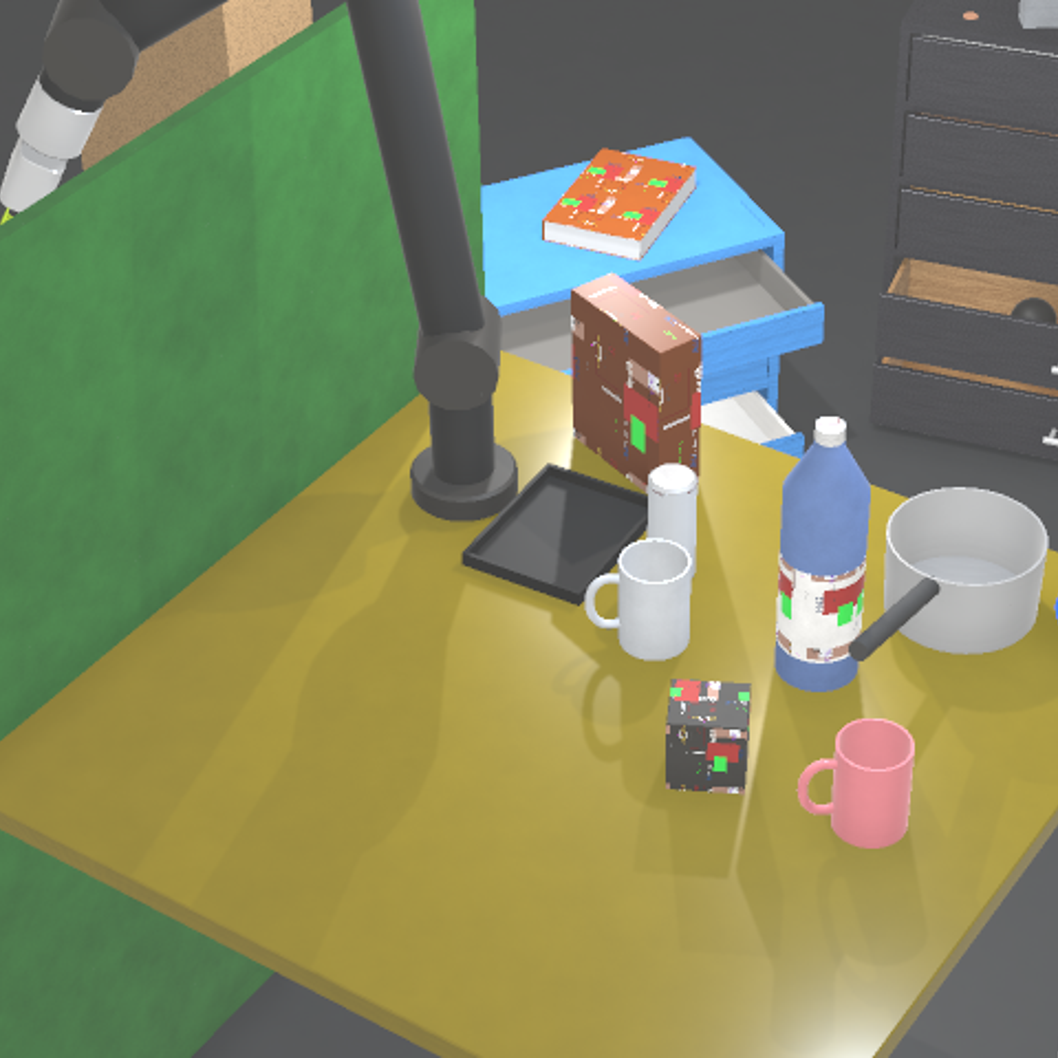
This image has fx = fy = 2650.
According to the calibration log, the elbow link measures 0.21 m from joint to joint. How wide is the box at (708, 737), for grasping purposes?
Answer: Approximately 0.08 m.
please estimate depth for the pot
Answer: 2.93 m.
